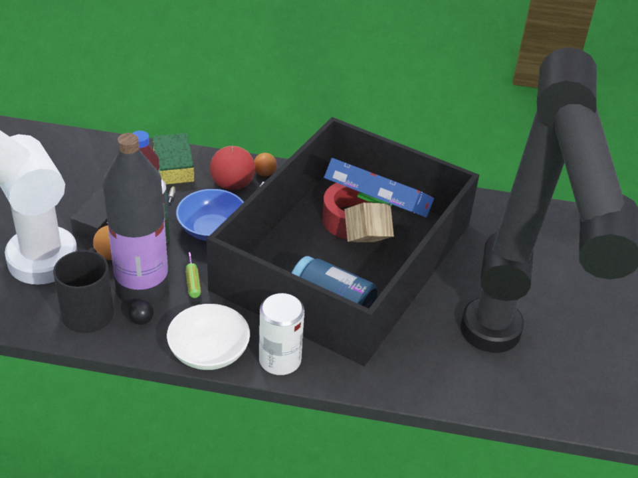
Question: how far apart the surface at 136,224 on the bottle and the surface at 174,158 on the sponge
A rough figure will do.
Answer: About 37 centimetres.

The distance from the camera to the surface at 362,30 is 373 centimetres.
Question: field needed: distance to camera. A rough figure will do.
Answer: 373 centimetres.

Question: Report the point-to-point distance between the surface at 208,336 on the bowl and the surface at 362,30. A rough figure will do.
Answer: About 238 centimetres.

